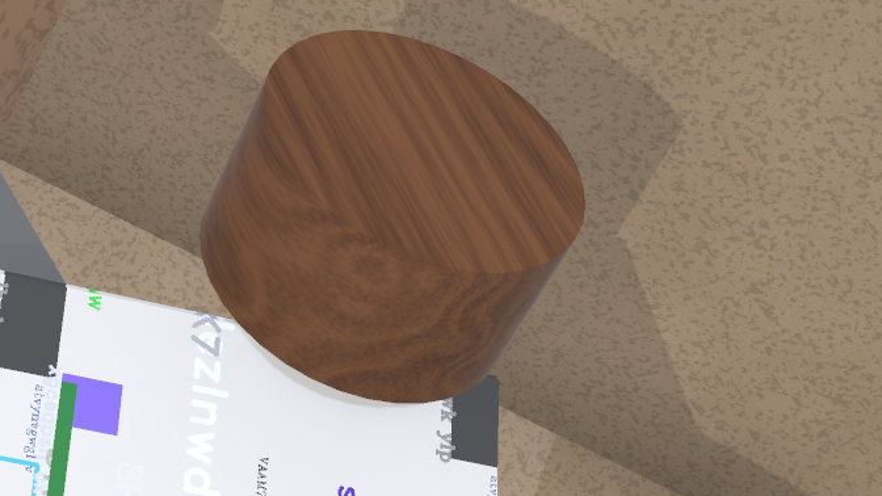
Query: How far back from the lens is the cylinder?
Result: About 29.6 cm.
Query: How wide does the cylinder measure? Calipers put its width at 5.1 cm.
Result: Based on your figure, 5.1 cm.
